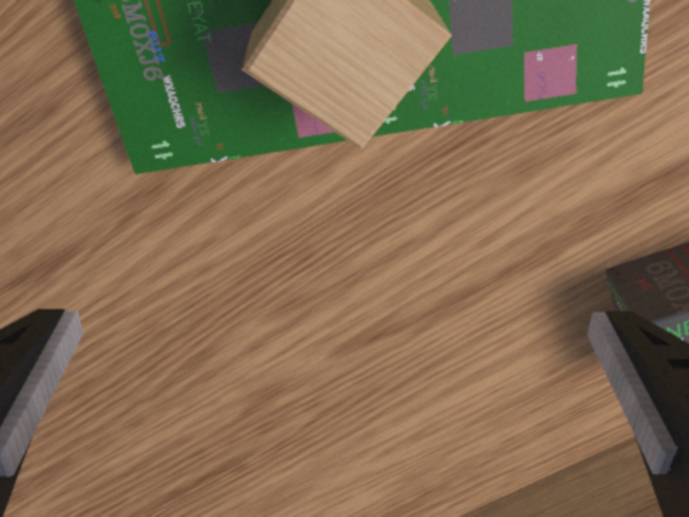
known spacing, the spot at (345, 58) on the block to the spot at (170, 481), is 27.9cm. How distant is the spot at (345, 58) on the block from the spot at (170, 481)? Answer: 27.9cm.
